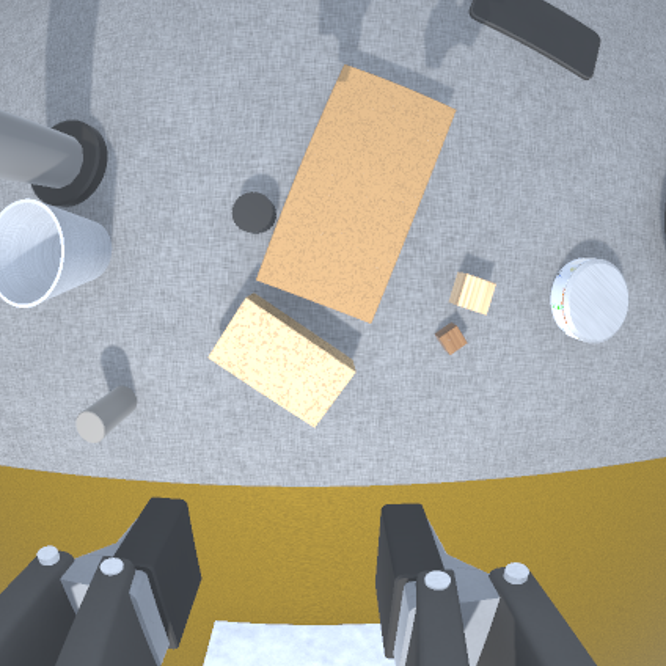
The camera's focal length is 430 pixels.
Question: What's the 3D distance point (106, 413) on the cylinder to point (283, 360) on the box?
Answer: Around 6.7 inches.

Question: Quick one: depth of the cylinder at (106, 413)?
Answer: Around 13.8 inches.

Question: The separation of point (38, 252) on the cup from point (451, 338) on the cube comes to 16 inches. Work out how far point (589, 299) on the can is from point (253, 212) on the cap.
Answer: Around 12.9 inches.

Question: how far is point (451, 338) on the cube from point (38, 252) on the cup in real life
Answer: 16 inches.

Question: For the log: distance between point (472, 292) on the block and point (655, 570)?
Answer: Around 83.2 inches.

